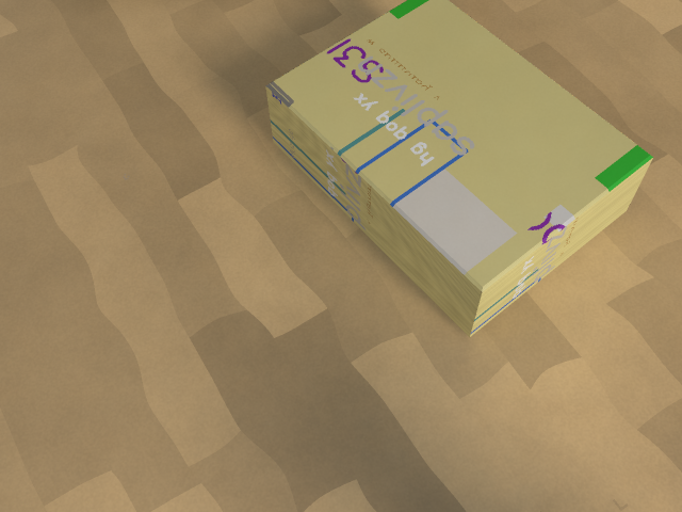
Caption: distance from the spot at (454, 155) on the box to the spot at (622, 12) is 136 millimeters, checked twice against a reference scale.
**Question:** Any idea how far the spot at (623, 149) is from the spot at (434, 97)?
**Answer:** ~66 millimeters

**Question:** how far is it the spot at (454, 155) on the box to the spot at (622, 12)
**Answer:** 136 millimeters

